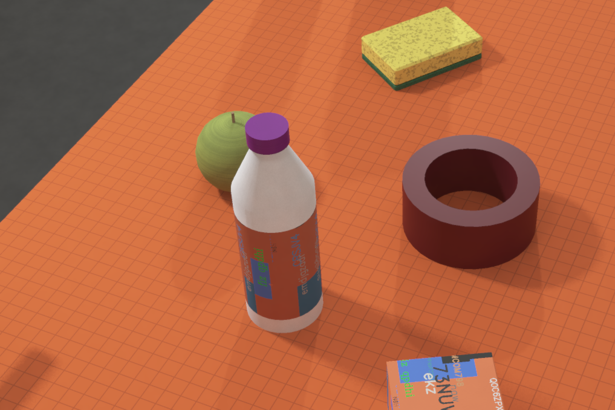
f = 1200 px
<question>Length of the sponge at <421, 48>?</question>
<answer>10.6 cm.</answer>
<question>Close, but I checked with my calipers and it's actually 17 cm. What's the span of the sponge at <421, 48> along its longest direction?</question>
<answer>17 cm.</answer>
